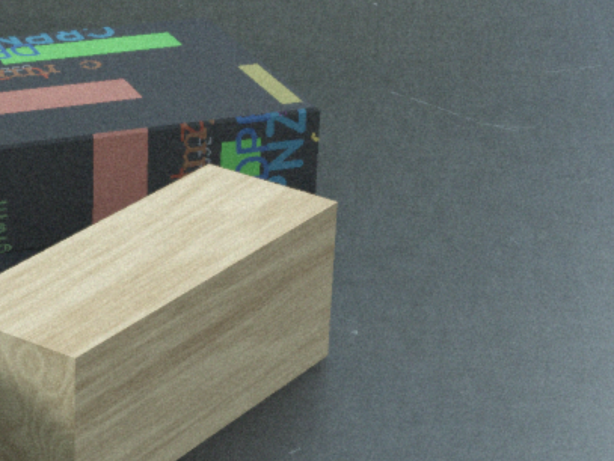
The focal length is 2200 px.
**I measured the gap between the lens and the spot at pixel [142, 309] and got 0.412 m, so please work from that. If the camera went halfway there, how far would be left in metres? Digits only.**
0.206

